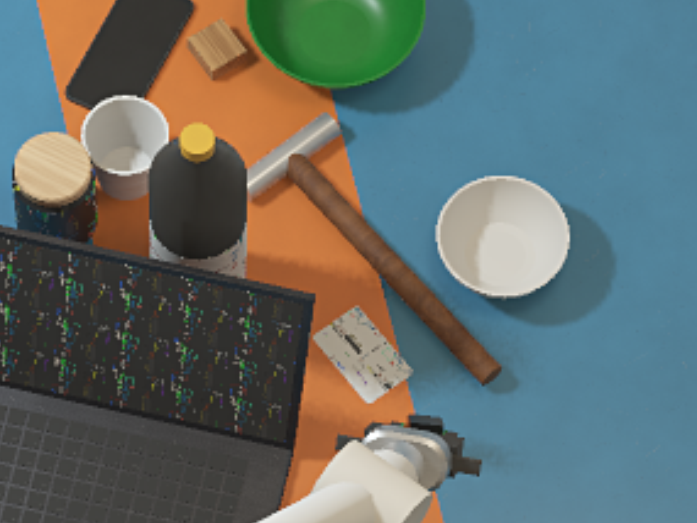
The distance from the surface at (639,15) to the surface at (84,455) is 0.7 m.
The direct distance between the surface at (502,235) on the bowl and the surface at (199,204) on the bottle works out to 0.39 m.
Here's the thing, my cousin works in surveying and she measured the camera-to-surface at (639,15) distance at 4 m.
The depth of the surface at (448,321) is 3.83 m.
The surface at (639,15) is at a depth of 4 m.
